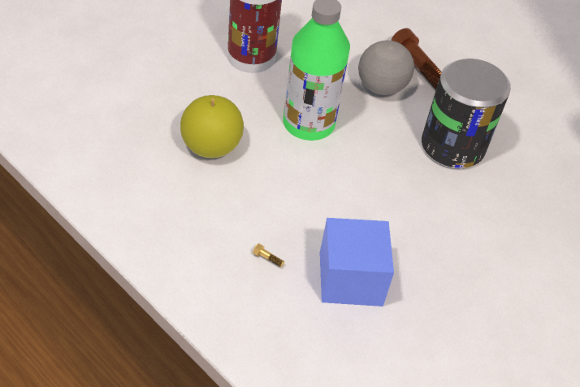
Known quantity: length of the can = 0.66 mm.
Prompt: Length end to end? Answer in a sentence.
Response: 0.66 mm can't be right. It looks like about 125 mm.

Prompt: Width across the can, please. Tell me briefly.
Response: Around 72 mm, I'd say.

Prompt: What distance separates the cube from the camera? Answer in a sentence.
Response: It's 838 mm away.

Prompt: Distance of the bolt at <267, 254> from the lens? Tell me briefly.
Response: 909 mm or so.

